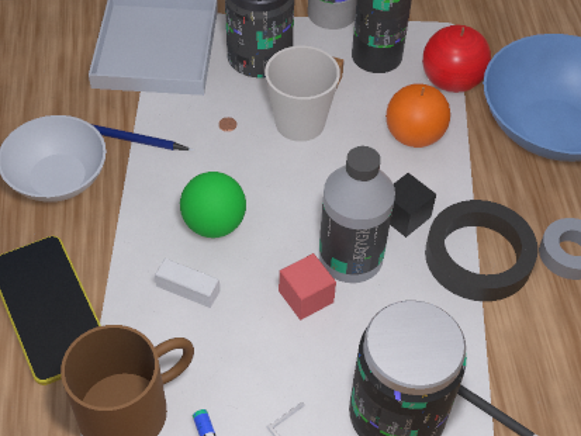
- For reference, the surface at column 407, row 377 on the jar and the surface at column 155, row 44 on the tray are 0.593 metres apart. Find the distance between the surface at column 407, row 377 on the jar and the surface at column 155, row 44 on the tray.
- 0.593 metres
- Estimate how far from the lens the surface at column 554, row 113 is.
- Approx. 1.135 metres
